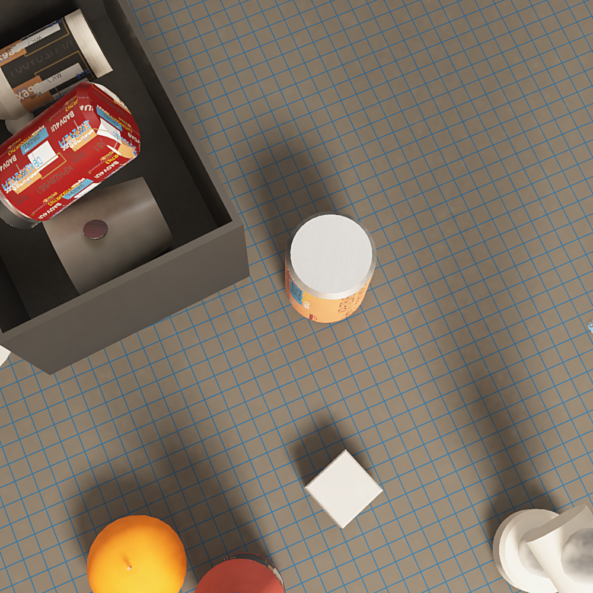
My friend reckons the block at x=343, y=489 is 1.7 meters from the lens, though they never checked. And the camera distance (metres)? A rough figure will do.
0.85
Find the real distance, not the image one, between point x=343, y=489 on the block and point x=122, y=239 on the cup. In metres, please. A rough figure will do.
0.28
